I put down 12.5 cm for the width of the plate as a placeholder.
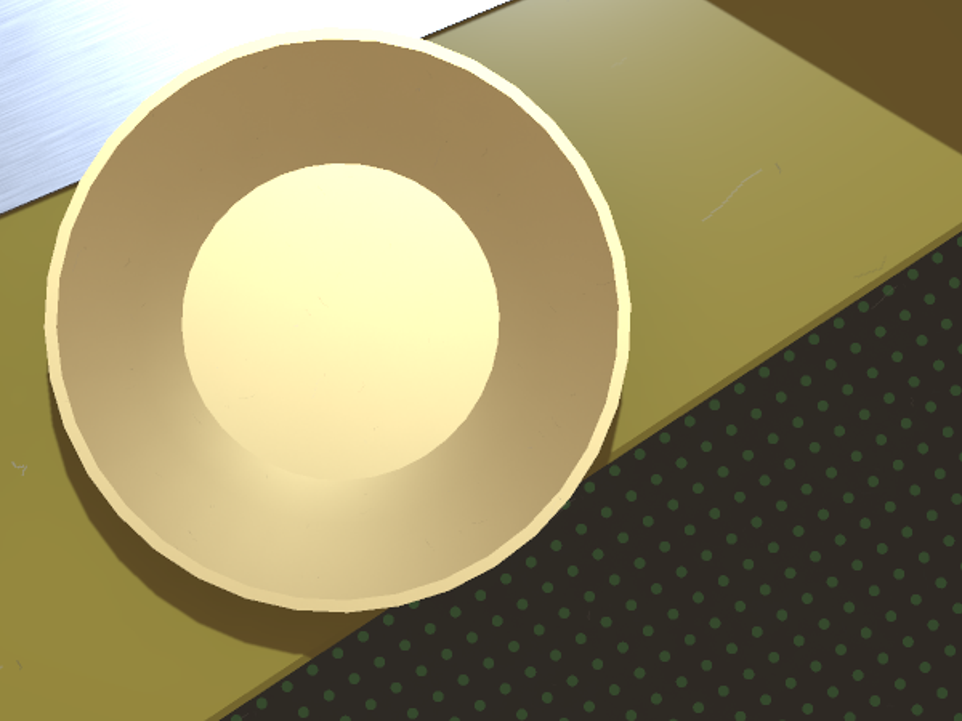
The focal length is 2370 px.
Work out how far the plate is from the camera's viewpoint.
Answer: Roughly 60.6 cm.
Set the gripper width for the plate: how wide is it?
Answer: 14.4 cm, roughly.
